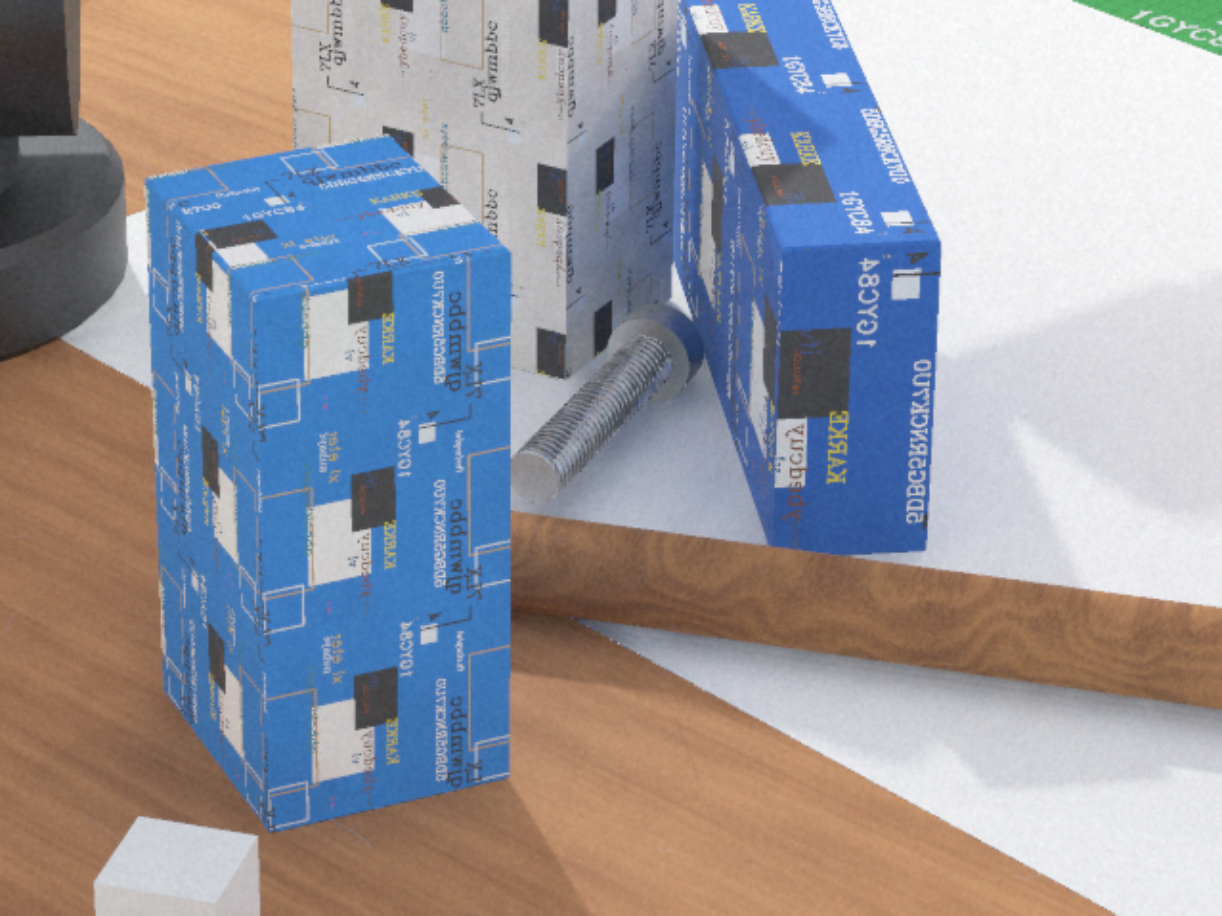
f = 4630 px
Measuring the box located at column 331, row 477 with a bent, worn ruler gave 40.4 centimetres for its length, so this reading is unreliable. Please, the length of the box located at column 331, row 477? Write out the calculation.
Distance ≈ 109.6 cm
Endpoints: (324, 146), (349, 813)
Size in the image = √((349 − 324)² + (813 − 146)²) = 667 px
True size = distance × size in the image ÷ focal length = 109.6 × 667 ÷ 4630 = 15.8 cm
